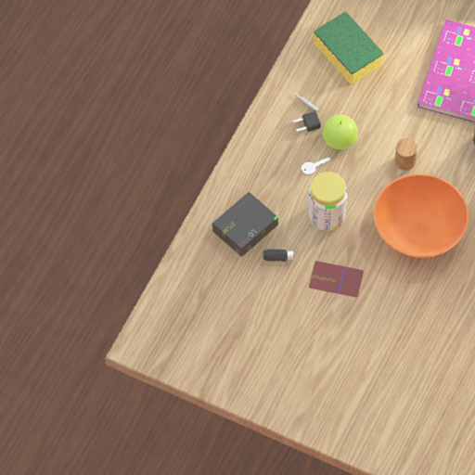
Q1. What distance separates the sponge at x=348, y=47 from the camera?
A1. 4.82 meters

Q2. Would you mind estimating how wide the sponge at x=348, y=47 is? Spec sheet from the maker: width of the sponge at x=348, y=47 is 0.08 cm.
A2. I think there's been a mix-up: it looks like 0.08 meters, not 0.08 cm.

